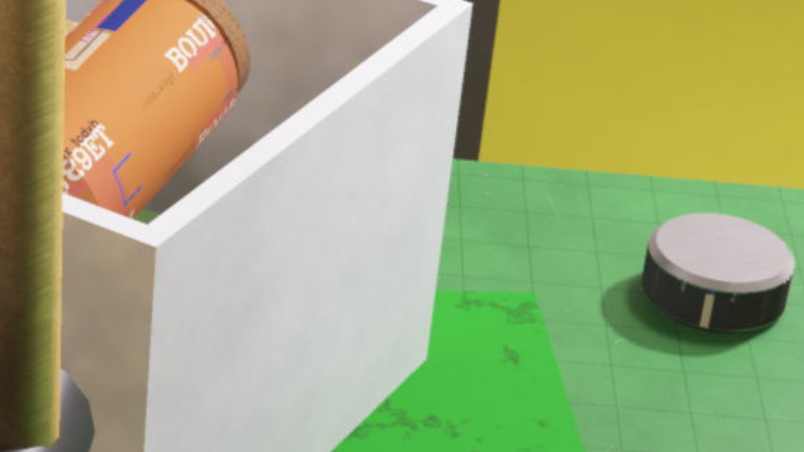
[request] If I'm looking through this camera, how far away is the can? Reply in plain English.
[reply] Roughly 1.45 m from the viewpoint.
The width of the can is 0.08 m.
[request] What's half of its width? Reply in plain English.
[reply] It works out to 0.04 m.
